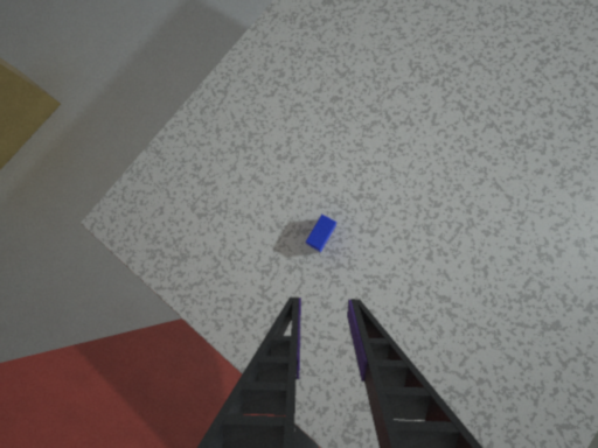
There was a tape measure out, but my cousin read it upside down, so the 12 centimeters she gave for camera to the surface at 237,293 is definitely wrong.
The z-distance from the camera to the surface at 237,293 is 39 centimeters.
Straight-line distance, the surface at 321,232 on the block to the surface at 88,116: 165 centimeters.
